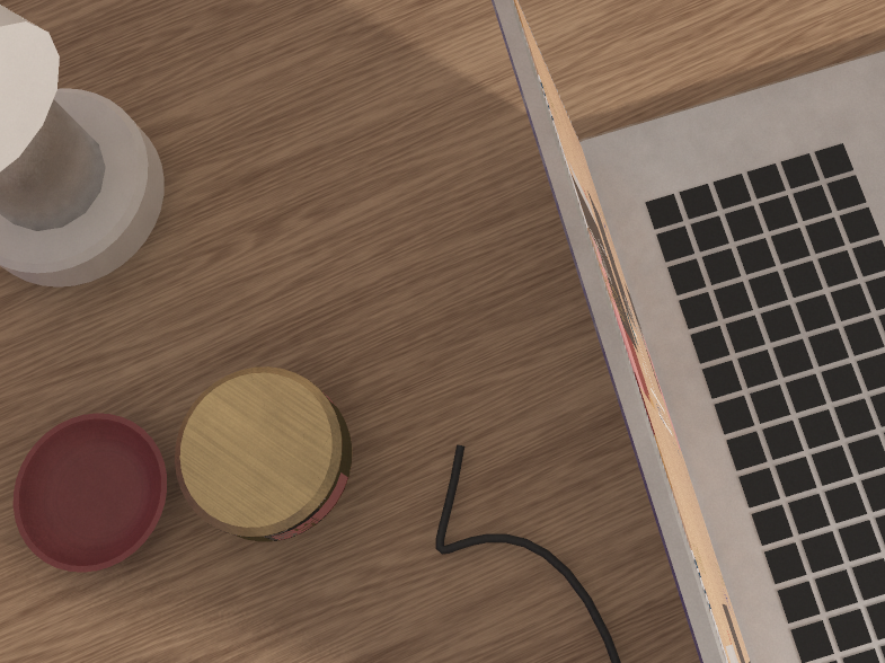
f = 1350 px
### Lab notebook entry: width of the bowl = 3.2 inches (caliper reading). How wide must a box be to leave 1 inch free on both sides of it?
That would be 5.2 inches.

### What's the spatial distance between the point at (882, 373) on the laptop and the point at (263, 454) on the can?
12.5 inches

